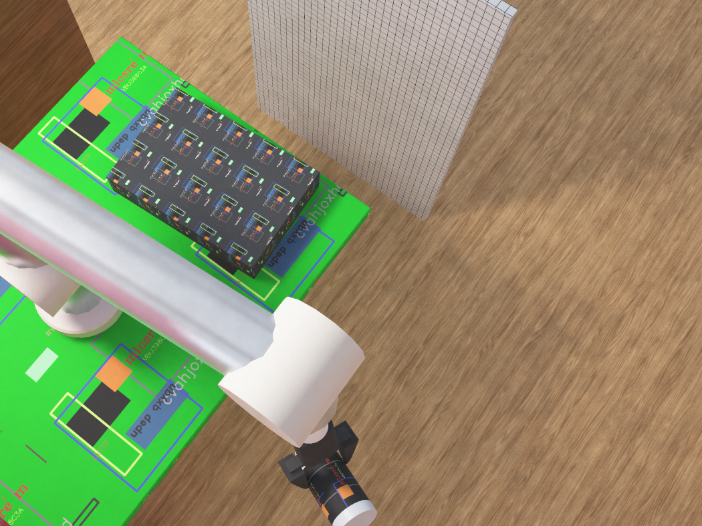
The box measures 20cm across.
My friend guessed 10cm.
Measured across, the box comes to 20cm.
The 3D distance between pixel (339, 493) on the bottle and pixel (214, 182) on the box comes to 53cm.
